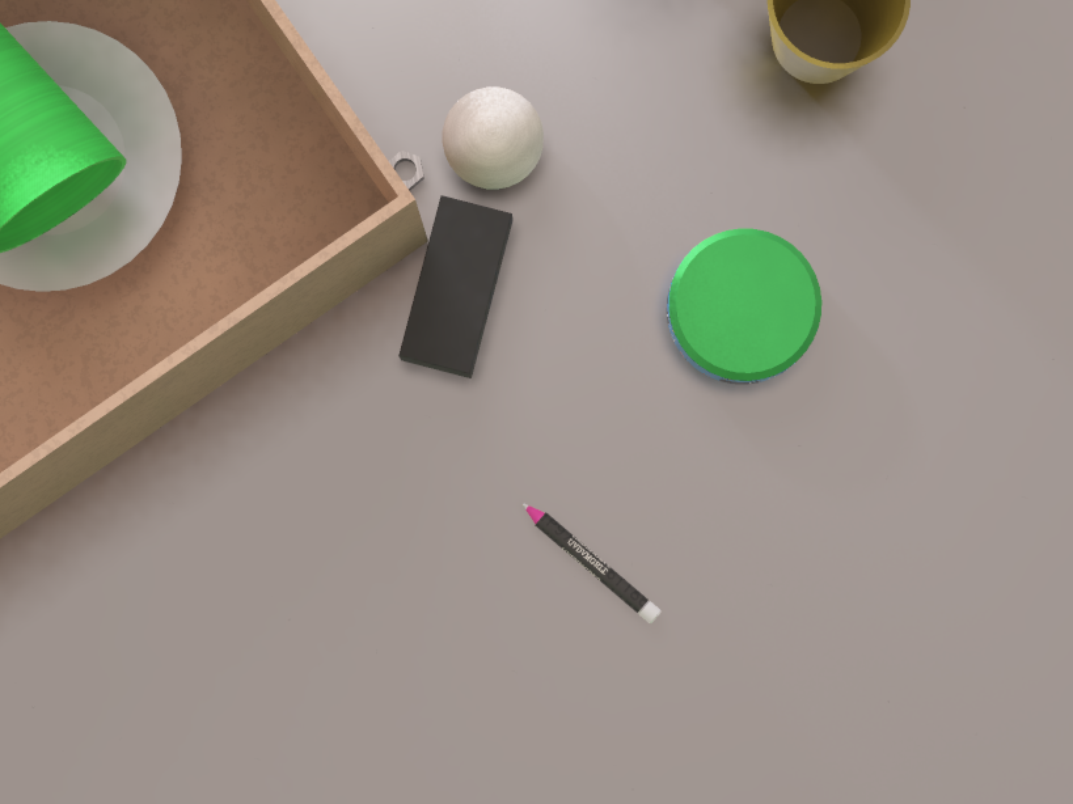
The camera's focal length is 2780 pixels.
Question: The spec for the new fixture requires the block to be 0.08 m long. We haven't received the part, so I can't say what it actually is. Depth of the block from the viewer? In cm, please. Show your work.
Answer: Physical span ≈ 9.5 cm
Opposite edges: (434, 369), (477, 204)
Span in the image = √((477 − 434)² + (369 − 204)²) = 171 px
Depth = focal length × physical span / span in the image = 2780 × 9.5 / 171 = 154.4 cm
